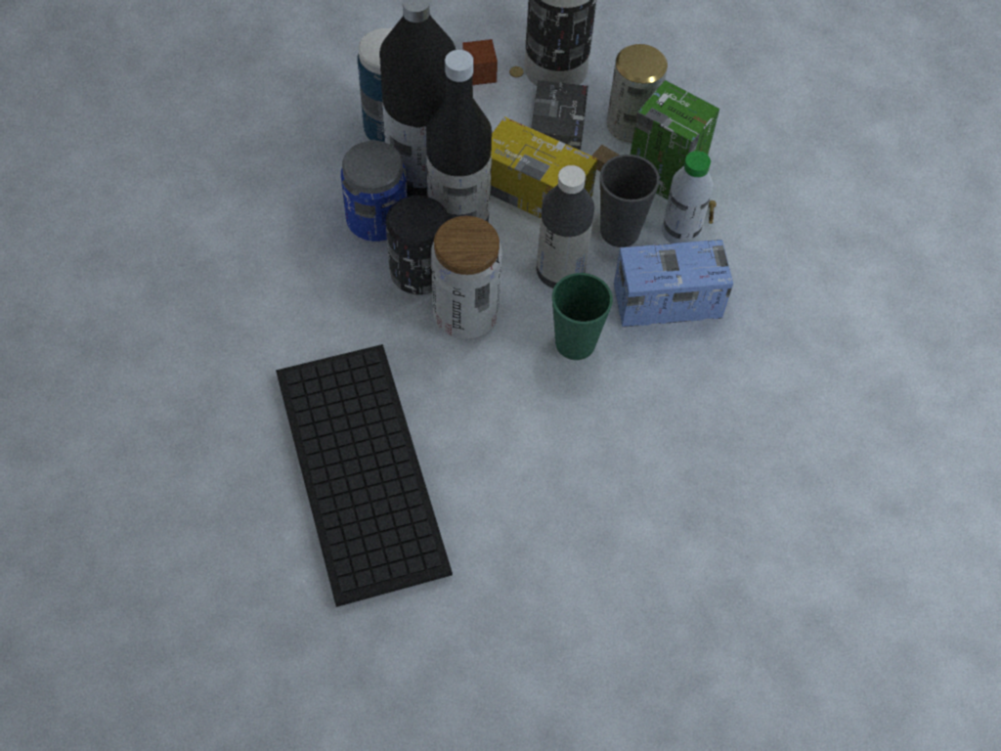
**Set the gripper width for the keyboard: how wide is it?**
0.13 m.

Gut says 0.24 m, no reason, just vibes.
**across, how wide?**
0.13 m.

